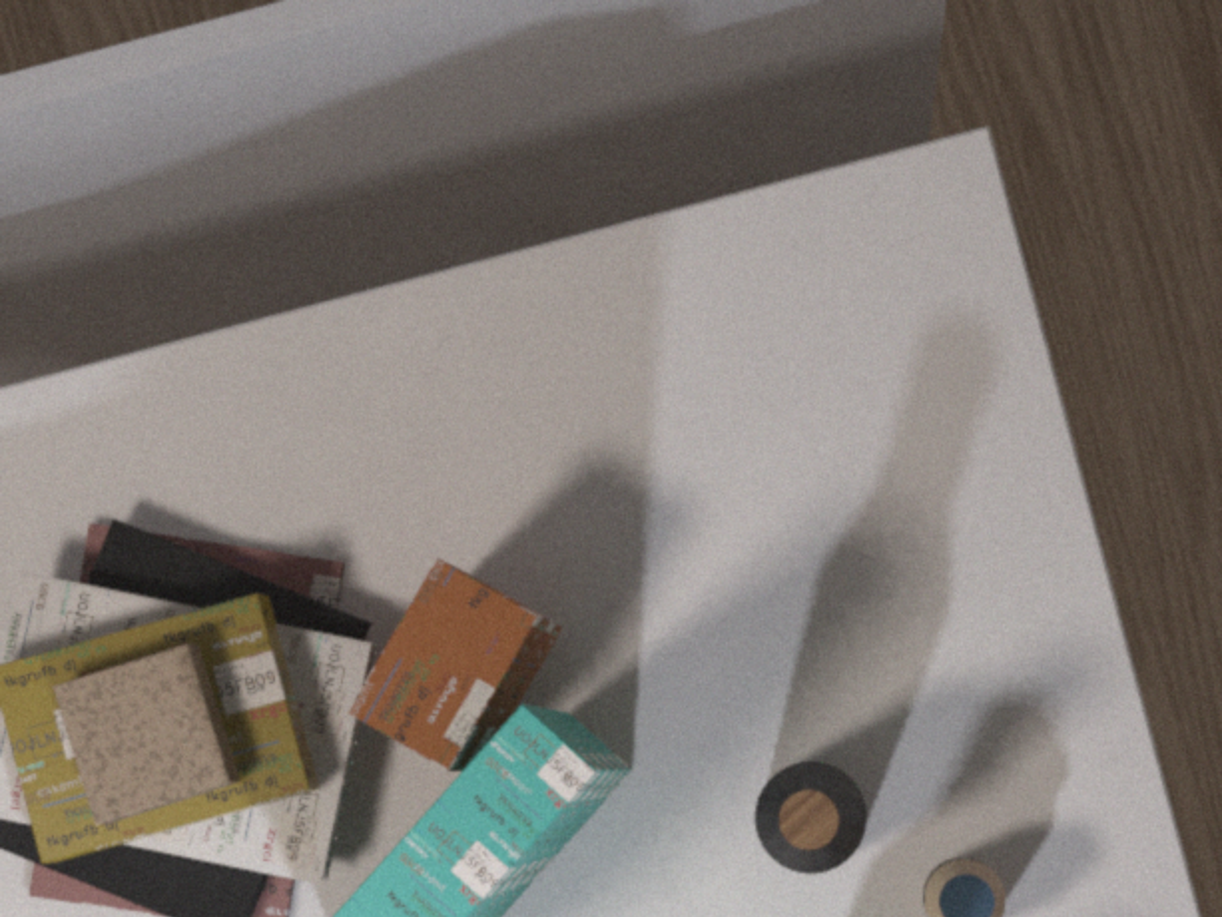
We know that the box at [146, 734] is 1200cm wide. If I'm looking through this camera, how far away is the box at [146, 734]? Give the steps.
1200cm can't be right, so I'll go by the picture.
Actual size: about 8.0 cm
Opposite edges: (74, 756), (219, 711)
Size in pixels = sqrt((219 - 74)^2 + (756 - 711)^2) = 152 px
Focal length: about 3710 px
Depth = focal length * actual size / size in pixels = 3710 * 8.0 / 152 = 195.3 cm
